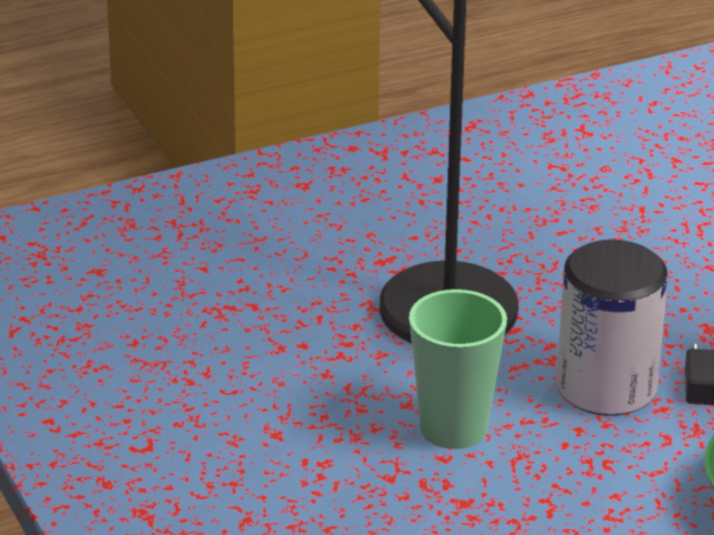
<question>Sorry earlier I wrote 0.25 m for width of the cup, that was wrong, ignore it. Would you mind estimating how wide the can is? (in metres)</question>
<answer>~0.07 m.</answer>
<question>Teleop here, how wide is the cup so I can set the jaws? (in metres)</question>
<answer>~0.06 m.</answer>
